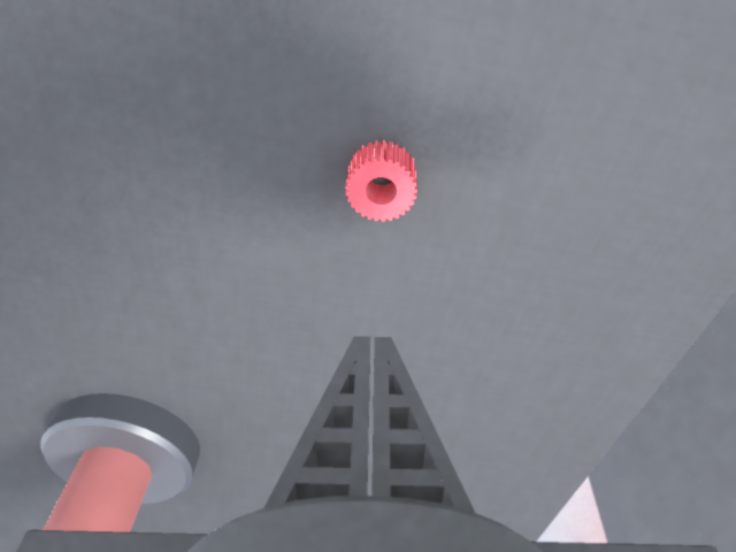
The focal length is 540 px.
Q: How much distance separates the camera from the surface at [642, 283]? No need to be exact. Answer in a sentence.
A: That's 24 cm.
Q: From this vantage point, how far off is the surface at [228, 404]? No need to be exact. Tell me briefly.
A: Roughly 31 cm from the viewpoint.
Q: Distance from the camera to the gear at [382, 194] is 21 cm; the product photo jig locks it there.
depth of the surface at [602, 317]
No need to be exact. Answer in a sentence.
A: It's 25 cm away.
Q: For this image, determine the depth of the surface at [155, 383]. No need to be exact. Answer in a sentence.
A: The depth is 30 cm.
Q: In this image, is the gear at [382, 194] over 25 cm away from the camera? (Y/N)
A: N
